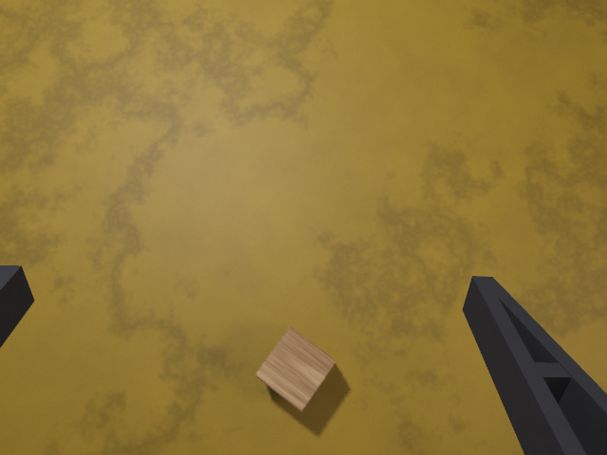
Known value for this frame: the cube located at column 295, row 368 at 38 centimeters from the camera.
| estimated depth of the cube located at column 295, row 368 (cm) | 38 |
